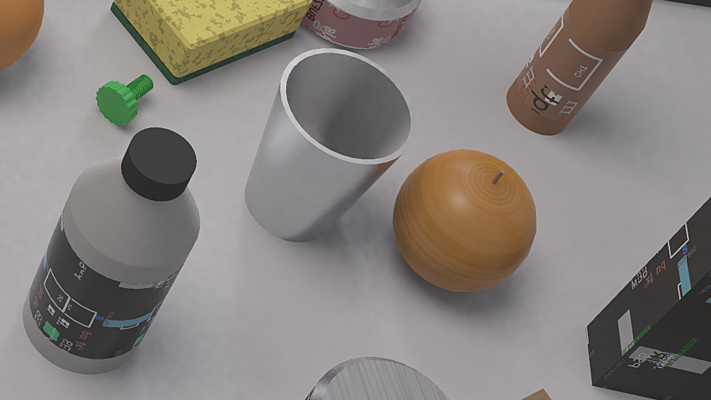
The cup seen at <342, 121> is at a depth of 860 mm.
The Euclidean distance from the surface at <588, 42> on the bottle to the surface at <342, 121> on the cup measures 163 mm.
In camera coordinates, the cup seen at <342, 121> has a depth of 860 mm.
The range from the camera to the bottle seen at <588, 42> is 924 mm.
